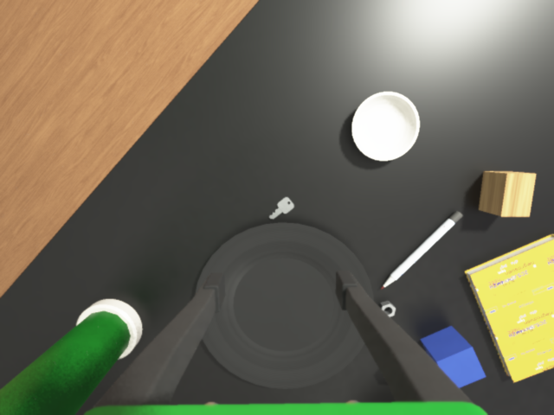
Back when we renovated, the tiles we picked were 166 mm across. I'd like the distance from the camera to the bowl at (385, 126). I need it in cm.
About 39.3 centimeters.
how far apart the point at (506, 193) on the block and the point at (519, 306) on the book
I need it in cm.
About 17.7 centimeters.
